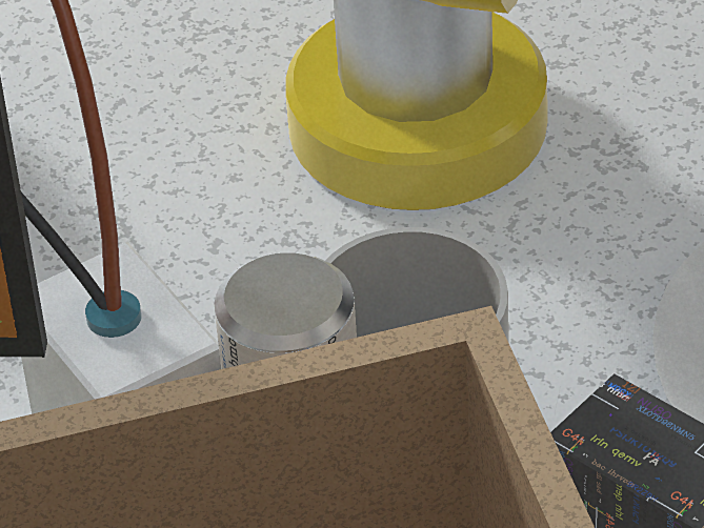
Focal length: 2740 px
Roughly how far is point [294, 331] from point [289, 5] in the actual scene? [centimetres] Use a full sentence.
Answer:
The segment joining point [294, 331] and point [289, 5] has a length of 39.1 cm.
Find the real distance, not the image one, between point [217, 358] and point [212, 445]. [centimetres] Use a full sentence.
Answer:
The vector from point [217, 358] to point [212, 445] has a length of 18.2 cm.
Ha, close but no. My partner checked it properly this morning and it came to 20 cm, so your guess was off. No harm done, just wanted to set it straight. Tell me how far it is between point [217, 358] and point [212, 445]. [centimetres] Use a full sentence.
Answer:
The direct distance between point [217, 358] and point [212, 445] works out to 20 cm.
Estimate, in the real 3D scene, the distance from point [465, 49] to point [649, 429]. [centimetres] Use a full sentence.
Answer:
Point [465, 49] and point [649, 429] are 24.4 cm apart.
